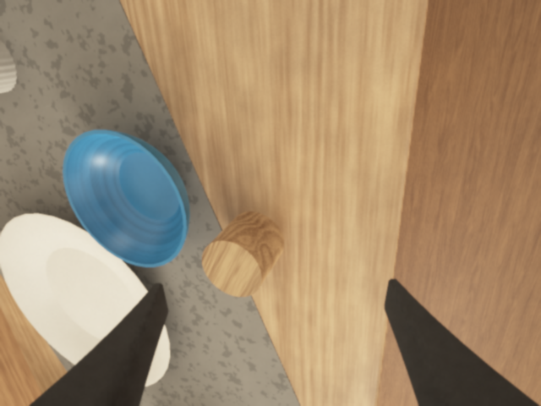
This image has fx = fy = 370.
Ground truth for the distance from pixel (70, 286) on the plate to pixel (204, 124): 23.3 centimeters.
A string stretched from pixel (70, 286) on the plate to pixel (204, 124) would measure 23.3 centimeters.
